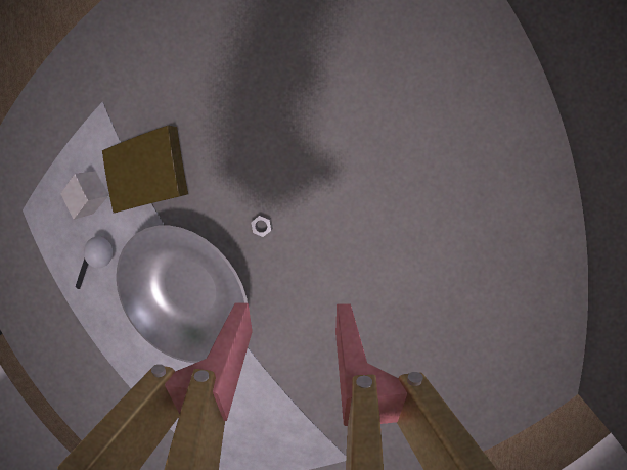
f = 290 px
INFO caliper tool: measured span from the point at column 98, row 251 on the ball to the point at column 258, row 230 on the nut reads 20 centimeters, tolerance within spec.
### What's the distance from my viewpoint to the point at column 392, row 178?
27.7 centimeters

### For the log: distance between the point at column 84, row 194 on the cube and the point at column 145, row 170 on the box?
8.7 centimeters

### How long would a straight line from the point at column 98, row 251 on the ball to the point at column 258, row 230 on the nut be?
20 centimeters

